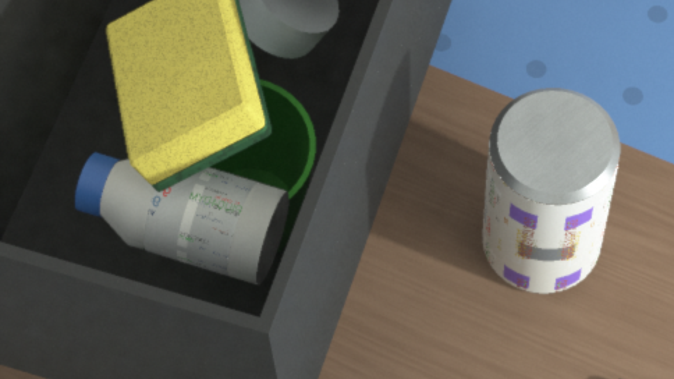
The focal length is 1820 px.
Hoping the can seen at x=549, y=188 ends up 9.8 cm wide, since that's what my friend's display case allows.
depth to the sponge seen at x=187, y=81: 88.2 cm
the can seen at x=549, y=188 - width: 6.3 cm
